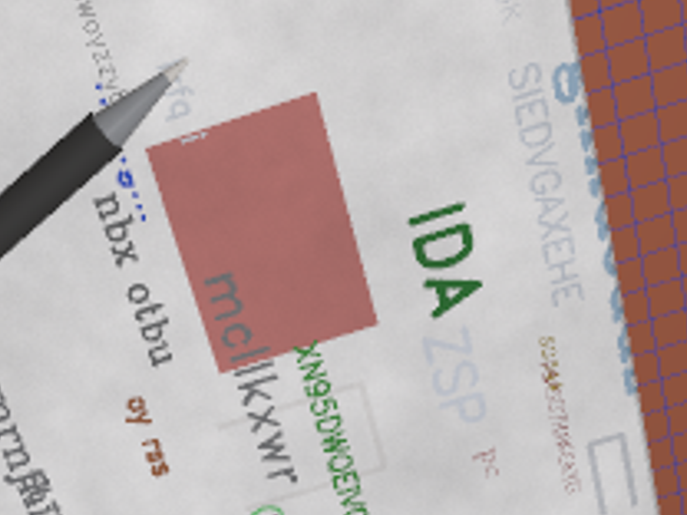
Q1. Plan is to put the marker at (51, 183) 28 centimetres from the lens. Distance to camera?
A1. Relative to the camera, the marker at (51, 183) sits at a depth of 38.7 centimetres.

